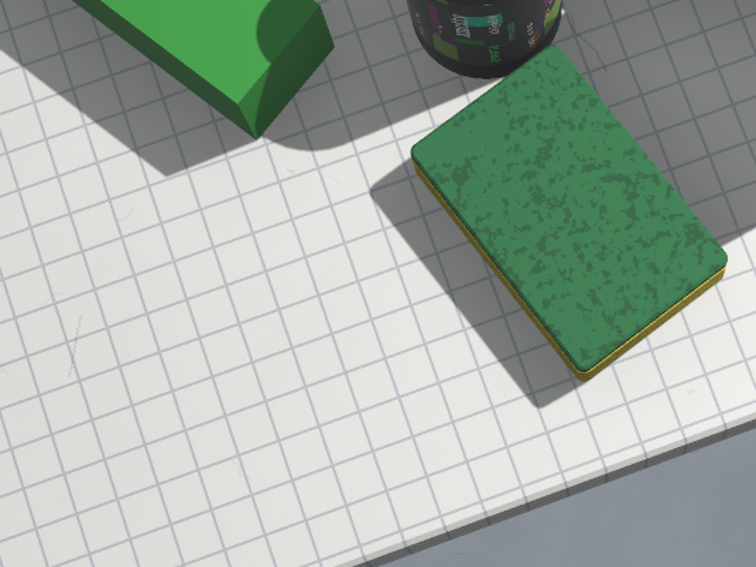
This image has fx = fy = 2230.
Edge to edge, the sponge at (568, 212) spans 69 mm.
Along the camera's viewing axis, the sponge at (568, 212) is 794 mm out.
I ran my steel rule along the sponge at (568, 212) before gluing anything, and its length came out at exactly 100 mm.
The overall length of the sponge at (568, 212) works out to 100 mm.
